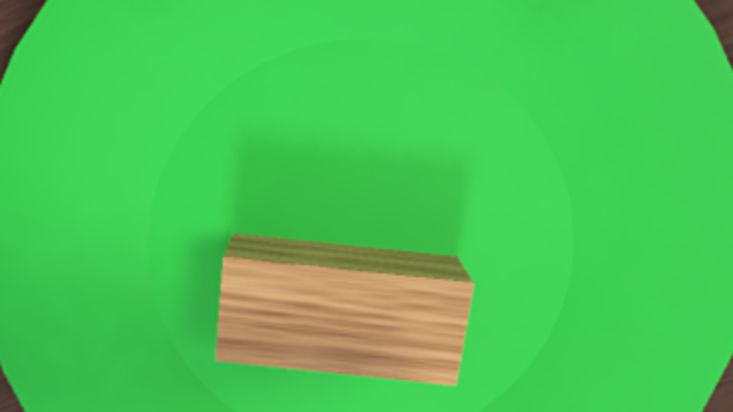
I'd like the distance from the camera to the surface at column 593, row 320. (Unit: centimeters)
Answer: 24.3 cm
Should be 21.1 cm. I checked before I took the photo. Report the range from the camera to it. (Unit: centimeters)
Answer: 21.1 cm
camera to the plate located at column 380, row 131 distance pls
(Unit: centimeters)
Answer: 19.8 cm
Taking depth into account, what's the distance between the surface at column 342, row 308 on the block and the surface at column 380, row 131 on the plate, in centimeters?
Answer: 4.8 cm
